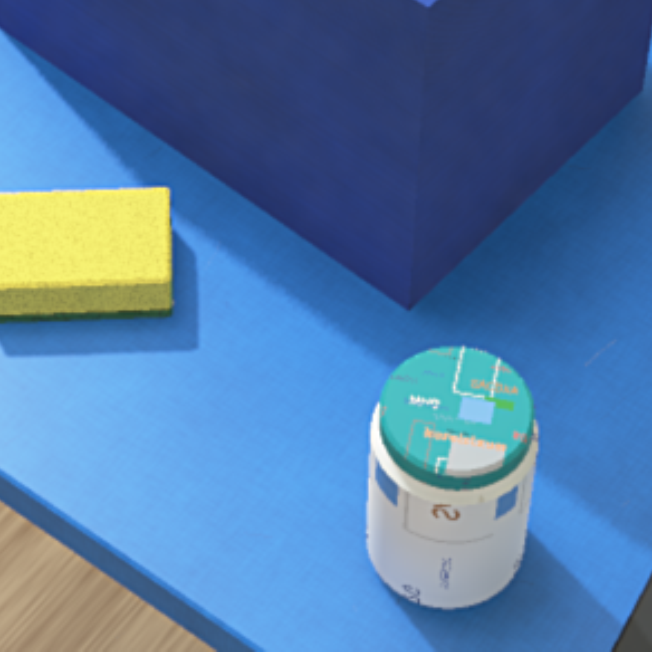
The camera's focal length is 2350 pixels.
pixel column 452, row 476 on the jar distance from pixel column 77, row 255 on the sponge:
10 inches
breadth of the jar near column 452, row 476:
3 inches
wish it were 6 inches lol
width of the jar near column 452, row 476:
3 inches
